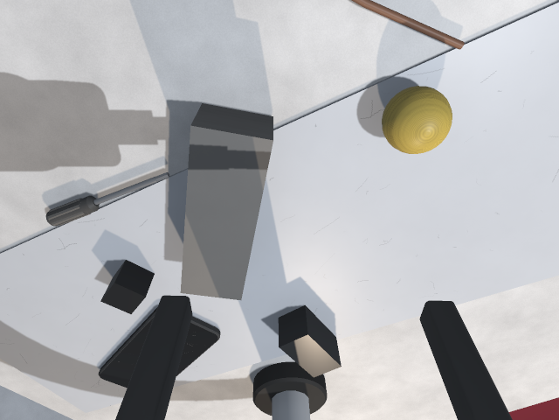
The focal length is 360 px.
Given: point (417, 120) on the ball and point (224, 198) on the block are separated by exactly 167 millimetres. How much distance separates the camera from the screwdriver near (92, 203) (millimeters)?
about 358 millimetres
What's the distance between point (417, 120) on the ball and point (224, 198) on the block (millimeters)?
167 millimetres
